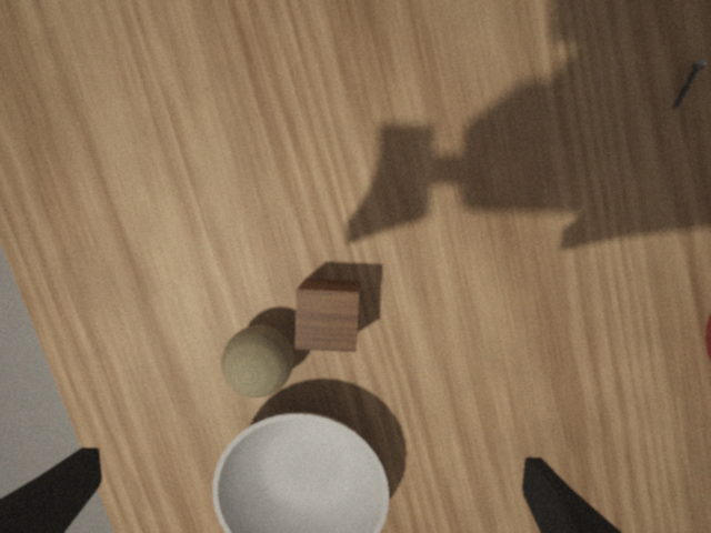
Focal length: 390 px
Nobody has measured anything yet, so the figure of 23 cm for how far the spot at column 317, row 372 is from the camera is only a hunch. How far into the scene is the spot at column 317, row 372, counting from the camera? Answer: 24 cm
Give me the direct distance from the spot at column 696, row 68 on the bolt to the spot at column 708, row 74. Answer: 1 cm
